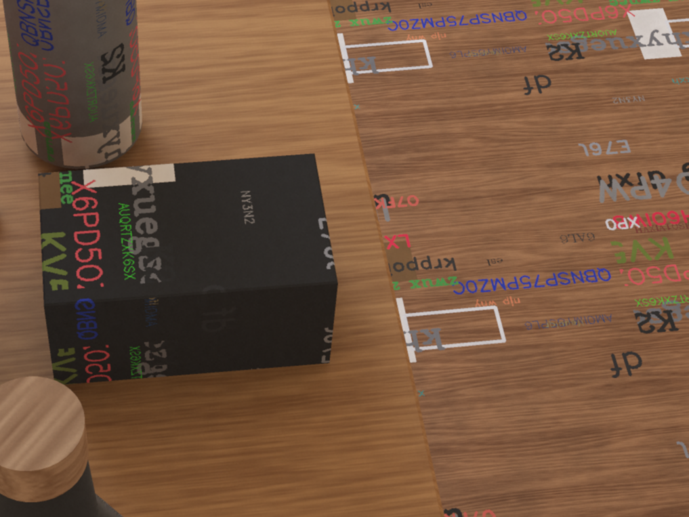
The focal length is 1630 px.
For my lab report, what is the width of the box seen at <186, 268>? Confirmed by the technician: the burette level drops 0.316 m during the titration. around 0.122 m
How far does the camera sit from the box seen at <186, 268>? around 0.684 m
